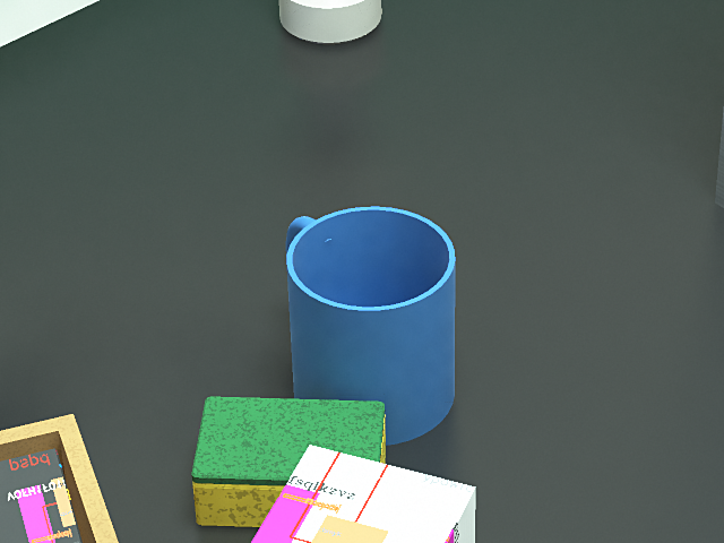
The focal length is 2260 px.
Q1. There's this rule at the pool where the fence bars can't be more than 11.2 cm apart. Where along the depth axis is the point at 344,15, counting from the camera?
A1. Along the camera's viewing axis, the point at 344,15 is 149.7 cm out.

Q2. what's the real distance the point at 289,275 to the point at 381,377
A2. In the real scene, the point at 289,275 and the point at 381,377 are separated by 7.2 cm, point to point.

